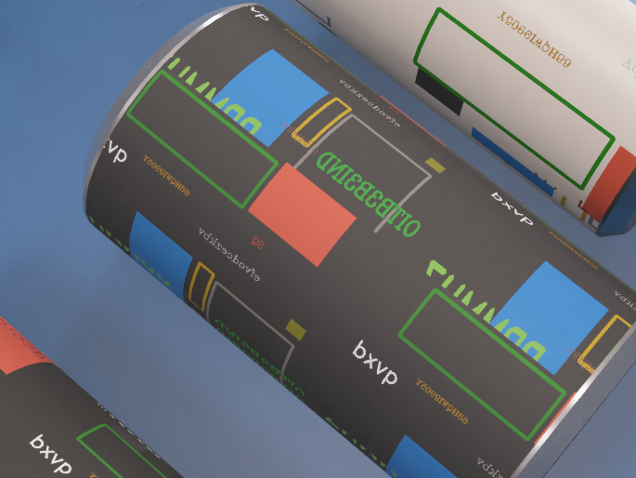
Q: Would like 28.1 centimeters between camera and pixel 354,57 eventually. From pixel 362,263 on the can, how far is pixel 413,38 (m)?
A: 0.062 metres
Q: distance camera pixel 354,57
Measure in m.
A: 0.386 metres
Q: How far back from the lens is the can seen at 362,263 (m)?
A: 0.298 metres
